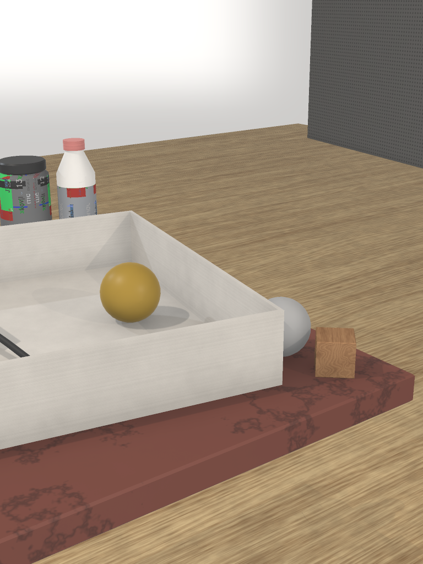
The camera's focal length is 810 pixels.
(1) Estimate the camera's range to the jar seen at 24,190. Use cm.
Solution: 111.8 cm.
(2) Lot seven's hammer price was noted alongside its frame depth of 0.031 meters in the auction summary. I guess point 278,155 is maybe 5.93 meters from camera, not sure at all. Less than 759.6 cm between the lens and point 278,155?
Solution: Yes.
